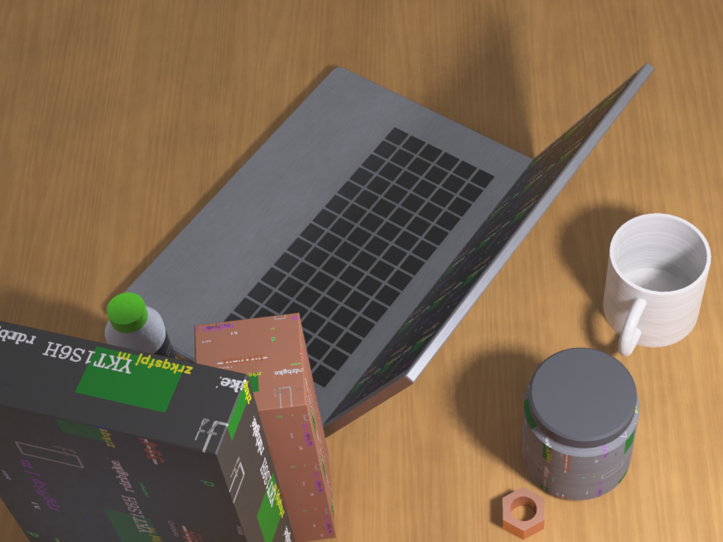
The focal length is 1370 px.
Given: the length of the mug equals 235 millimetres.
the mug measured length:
235 millimetres
